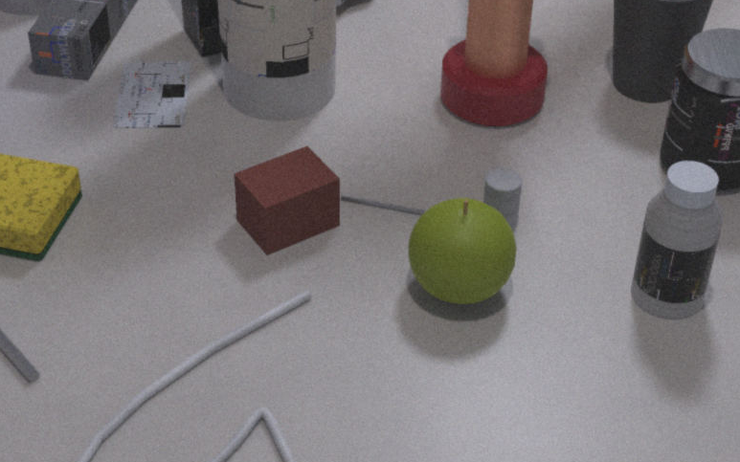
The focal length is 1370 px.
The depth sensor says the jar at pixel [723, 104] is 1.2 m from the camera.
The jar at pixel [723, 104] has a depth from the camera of 1.2 m.
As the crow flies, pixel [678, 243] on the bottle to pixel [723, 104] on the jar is 0.173 m.
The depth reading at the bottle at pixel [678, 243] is 1.092 m.
